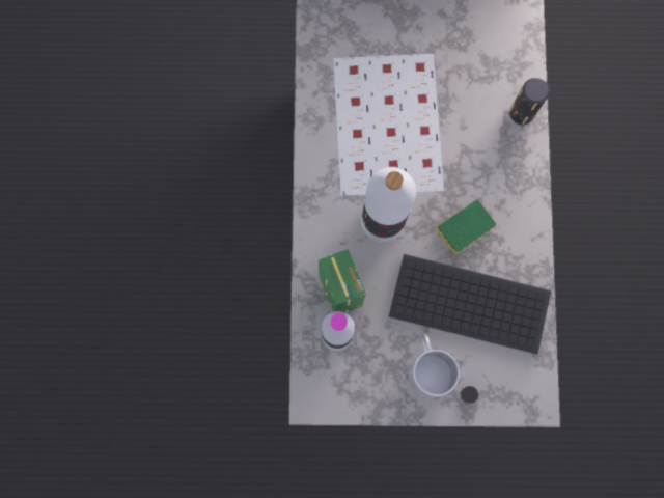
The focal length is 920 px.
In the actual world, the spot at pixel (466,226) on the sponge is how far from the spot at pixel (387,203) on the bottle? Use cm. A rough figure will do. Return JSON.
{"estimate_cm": 29}
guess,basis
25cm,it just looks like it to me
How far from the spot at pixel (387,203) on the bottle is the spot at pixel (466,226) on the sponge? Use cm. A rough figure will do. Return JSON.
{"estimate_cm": 29}
